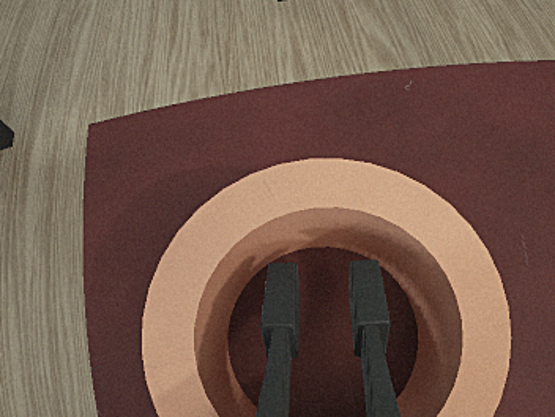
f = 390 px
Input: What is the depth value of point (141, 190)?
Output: Approximately 6.9 inches
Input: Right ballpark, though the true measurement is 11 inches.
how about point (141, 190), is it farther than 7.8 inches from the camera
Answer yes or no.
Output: Yes
